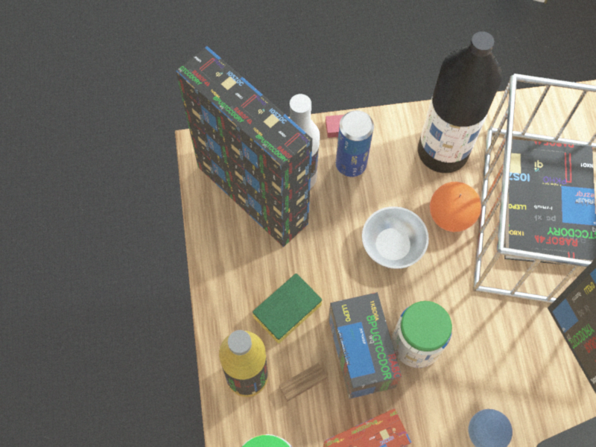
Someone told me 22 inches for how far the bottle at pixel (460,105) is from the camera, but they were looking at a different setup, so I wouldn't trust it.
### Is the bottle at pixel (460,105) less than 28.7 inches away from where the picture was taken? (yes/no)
no

